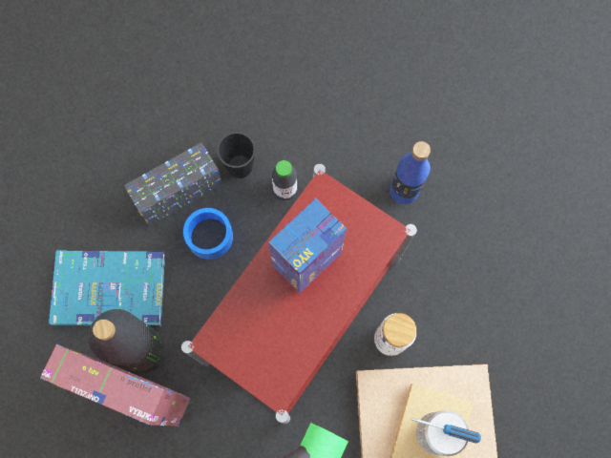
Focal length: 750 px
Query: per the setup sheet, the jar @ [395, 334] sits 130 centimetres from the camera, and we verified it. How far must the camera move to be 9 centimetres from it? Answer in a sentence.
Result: That would be 121 centimetres.
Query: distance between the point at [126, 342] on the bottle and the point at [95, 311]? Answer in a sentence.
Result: It comes to 27 centimetres.
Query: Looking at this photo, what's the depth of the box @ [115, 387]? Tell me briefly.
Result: 113 centimetres.
